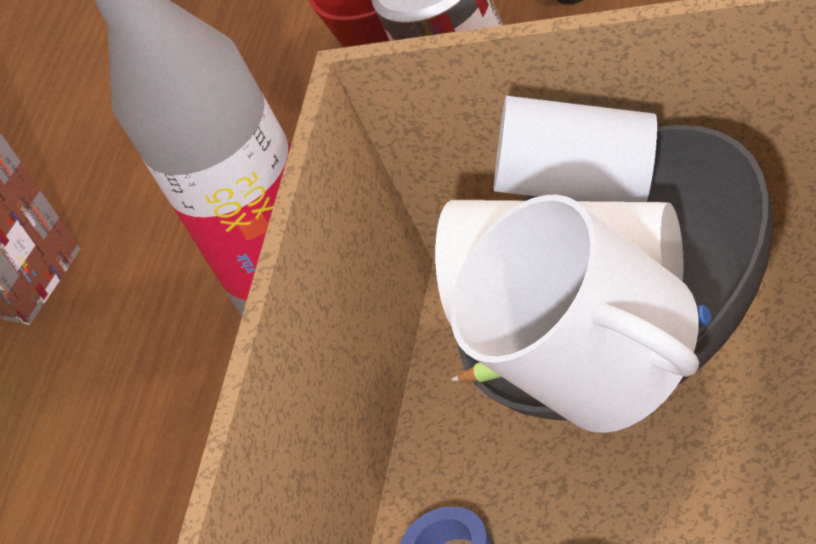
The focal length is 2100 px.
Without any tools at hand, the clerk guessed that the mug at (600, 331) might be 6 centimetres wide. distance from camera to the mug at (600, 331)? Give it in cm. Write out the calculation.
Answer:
Actual size ~ 11.3 cm
Opposite edges: (476, 243), (672, 390)
Size in the image = sqrt((672 - 476)**2 + (390 - 243)**2) = 245 px
Distance from the camera = focal length * actual size / size in the image = 2100 * 11.3 / 245 = 96.9 cm
